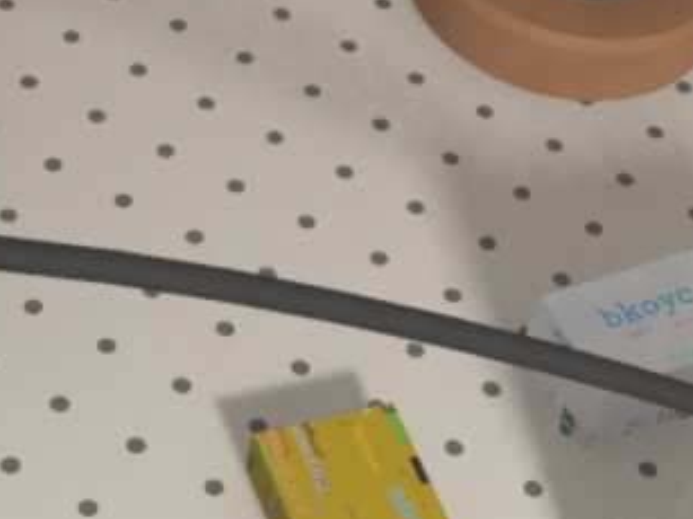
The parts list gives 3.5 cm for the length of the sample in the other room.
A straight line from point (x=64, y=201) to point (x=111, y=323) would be 6.1 cm long.
